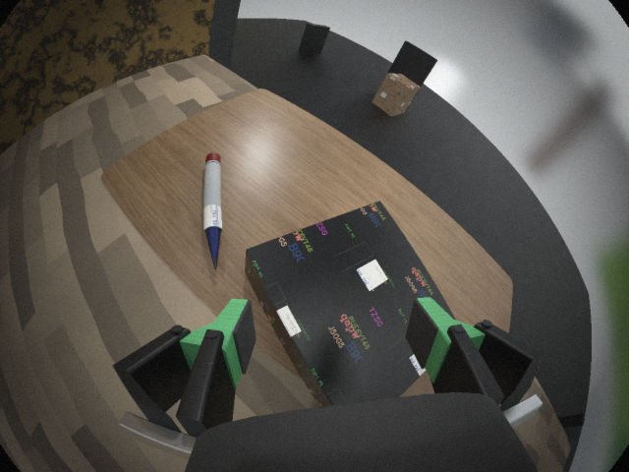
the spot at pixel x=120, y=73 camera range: 0.275 m
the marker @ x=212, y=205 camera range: 0.203 m
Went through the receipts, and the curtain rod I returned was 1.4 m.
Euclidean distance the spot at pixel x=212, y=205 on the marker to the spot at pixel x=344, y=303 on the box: 0.145 m
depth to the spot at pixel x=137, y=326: 0.147 m
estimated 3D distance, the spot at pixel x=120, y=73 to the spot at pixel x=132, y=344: 0.505 m
